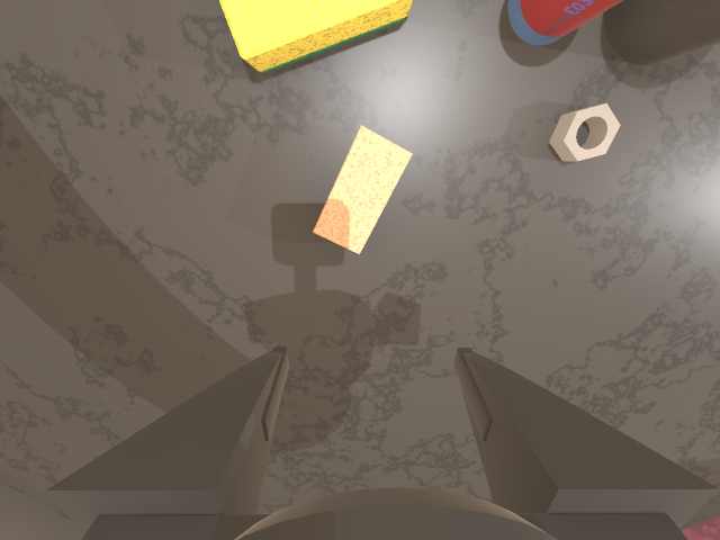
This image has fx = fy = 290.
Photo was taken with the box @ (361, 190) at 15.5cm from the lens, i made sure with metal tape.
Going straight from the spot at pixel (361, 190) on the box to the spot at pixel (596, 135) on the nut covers 13.3cm.
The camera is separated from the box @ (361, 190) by 15.5cm.
